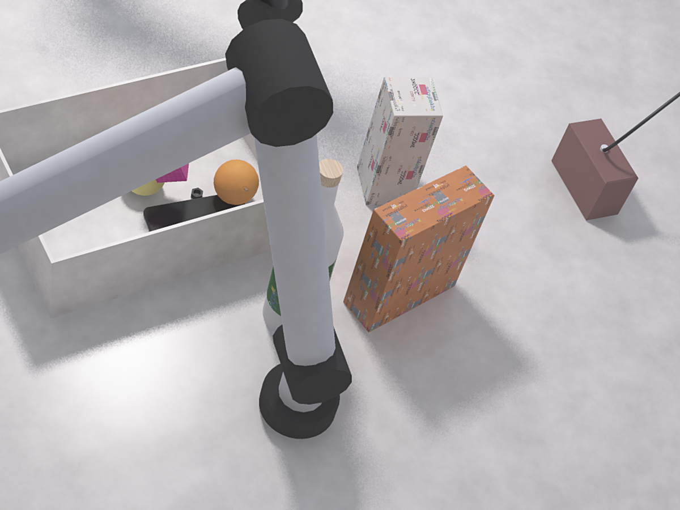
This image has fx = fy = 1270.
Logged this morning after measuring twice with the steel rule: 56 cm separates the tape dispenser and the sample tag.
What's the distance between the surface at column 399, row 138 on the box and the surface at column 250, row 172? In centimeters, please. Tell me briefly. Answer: The distance is about 21.2 cm.
